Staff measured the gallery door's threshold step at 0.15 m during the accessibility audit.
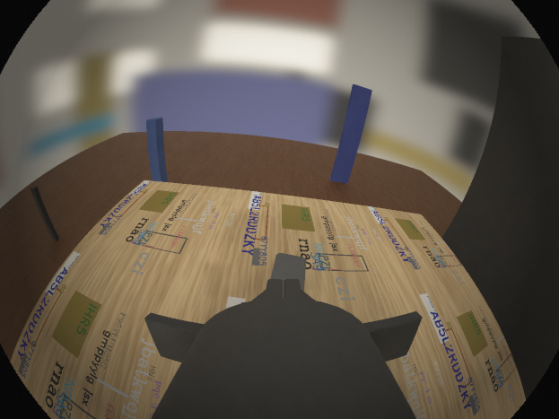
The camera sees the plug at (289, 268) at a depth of 0.164 m.
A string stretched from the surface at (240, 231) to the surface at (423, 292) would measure 0.262 m.
